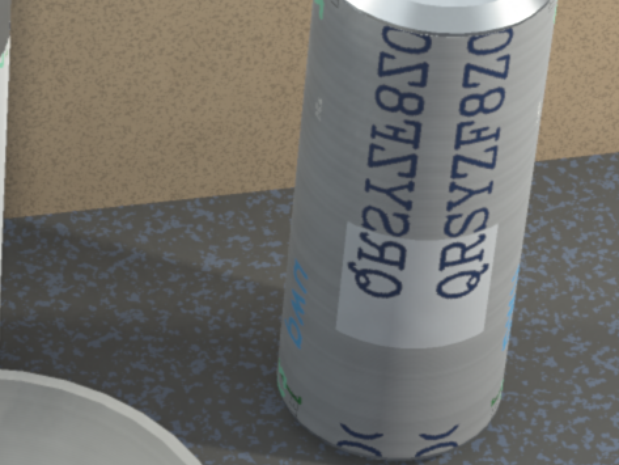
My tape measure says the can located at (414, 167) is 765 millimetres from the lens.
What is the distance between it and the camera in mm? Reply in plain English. Depth: 765 millimetres.
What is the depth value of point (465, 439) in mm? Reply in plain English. The depth is 815 millimetres.
